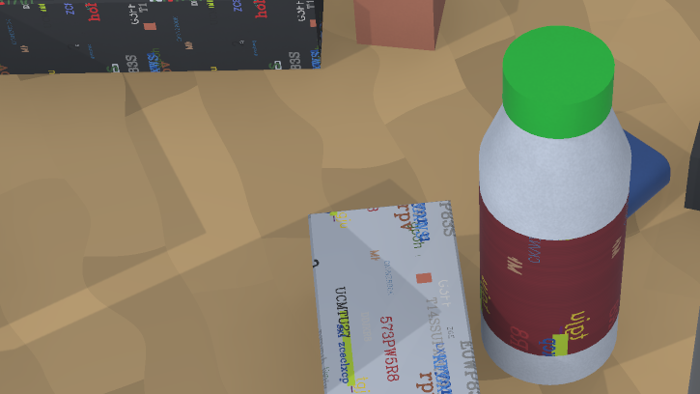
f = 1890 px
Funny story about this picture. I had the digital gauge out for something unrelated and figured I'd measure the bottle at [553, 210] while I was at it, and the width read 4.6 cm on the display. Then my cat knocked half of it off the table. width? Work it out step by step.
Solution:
True size ~ 4.6 cm (given)
There's nothing to calculate: the width is 4.6 cm.
